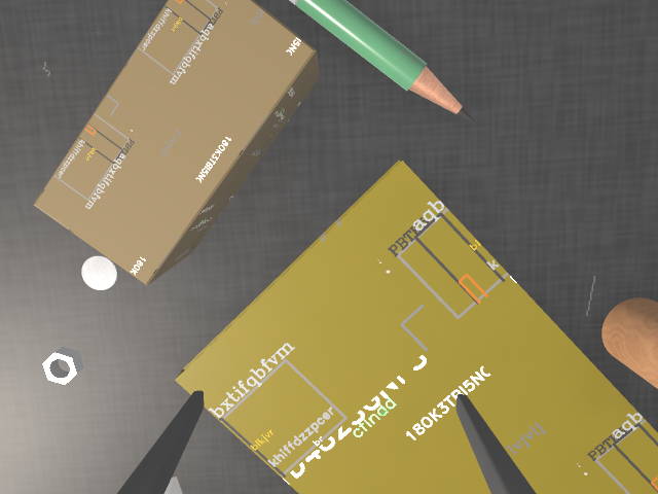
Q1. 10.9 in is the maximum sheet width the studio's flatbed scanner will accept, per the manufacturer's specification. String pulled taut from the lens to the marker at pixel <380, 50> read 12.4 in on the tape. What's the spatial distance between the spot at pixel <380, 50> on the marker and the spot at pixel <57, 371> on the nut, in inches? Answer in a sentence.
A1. A string stretched from the spot at pixel <380, 50> on the marker to the spot at pixel <57, 371> on the nut would measure 12.2 in.

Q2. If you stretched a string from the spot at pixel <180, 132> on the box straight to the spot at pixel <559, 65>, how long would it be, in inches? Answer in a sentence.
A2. Measured in 3D, the distance from the spot at pixel <180, 132> on the box to the spot at pixel <559, 65> is 9.6 in.

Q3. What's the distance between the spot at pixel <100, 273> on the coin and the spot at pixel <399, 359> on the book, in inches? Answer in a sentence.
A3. The direct distance between the spot at pixel <100, 273> on the coin and the spot at pixel <399, 359> on the book works out to 8.4 in.

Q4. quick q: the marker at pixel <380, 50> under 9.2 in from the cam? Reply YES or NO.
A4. NO

